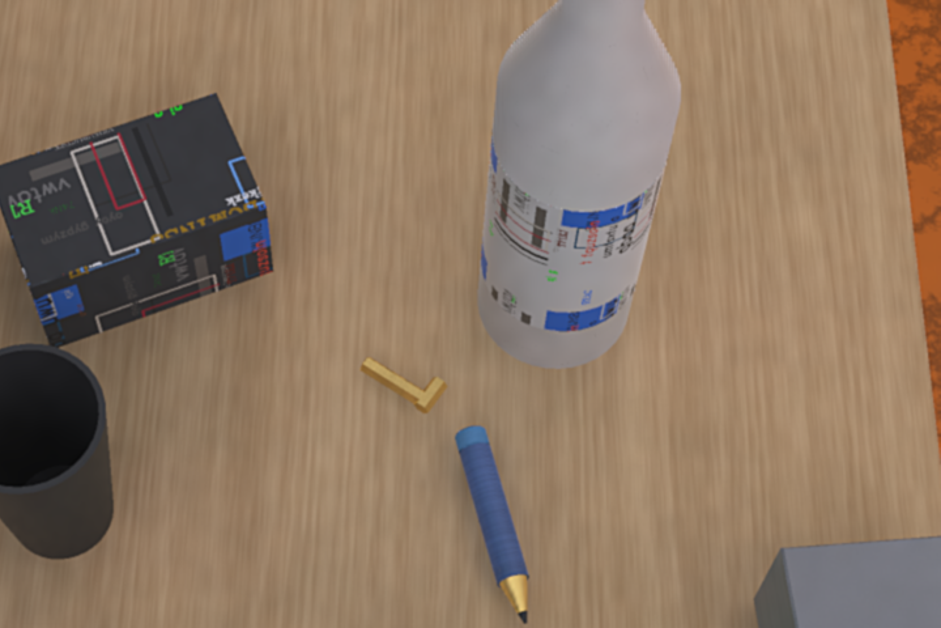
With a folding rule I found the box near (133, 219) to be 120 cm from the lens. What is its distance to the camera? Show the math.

Depth = 120.0 cm (as stated)
There's nothing to calculate: the depth is 120.0 cm.
